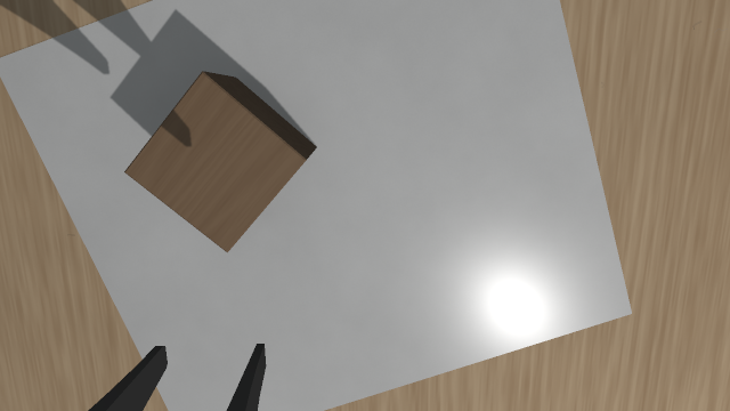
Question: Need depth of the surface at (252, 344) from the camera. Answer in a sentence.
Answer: The distance from the camera to the surface at (252, 344) is 11.7 inches.

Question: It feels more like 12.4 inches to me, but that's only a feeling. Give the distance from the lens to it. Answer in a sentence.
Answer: The surface at (252, 344) has a depth from the camera of 11.7 inches.

